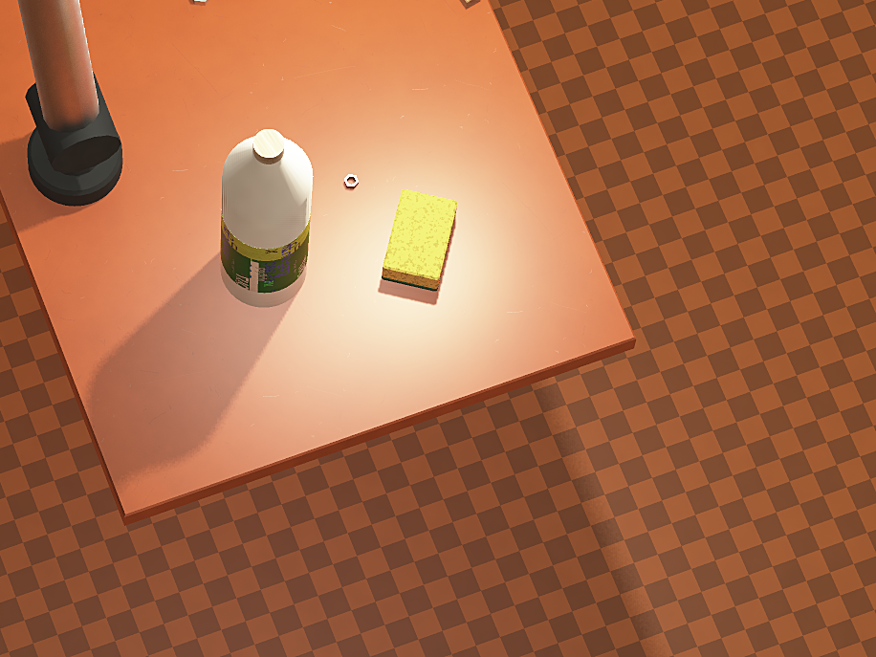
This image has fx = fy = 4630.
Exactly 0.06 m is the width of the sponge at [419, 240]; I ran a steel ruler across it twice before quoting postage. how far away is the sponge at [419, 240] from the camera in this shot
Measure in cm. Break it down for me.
True span = 6.0 cm (as stated)
Opposite edges: (391, 233), (447, 247)
Span in the image = √((447 − 391)² + (247 − 233)²) = 58 px
Distance from the camera = focal length × true span / span in the image = 4630 × 6.0 / 58 = 479.0 cm
